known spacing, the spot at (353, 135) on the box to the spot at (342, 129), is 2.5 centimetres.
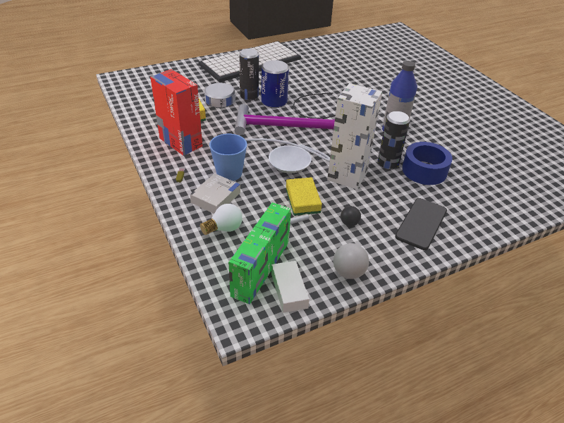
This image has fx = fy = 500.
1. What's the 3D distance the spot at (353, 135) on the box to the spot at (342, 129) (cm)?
2.5 centimetres
